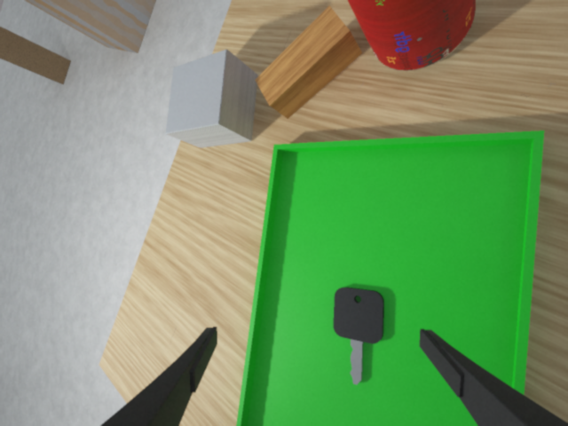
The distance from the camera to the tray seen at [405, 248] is 16 cm.
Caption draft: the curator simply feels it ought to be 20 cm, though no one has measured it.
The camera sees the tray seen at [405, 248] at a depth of 16 cm.
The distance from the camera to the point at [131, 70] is 169 cm.
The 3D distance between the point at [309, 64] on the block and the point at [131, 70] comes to 186 cm.
